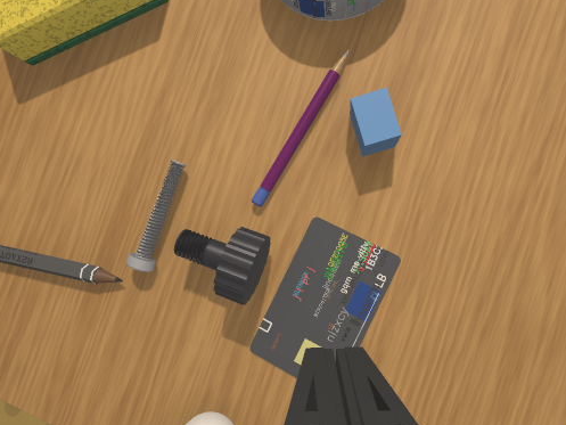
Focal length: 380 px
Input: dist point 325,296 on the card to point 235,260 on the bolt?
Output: Around 6 centimetres
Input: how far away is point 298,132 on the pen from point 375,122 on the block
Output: Around 4 centimetres
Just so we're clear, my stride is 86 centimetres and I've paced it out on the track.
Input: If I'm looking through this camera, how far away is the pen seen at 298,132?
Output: Around 22 centimetres
